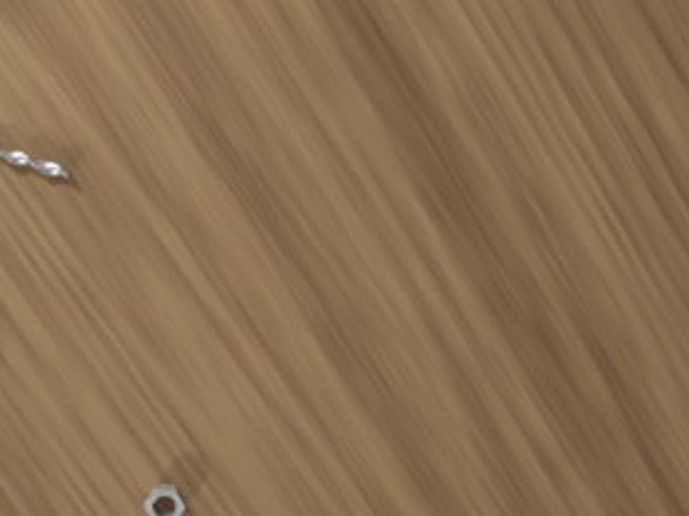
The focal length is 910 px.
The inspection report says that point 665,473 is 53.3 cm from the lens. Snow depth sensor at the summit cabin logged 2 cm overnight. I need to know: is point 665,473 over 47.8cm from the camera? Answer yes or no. yes
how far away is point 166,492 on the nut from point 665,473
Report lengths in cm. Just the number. 28.3
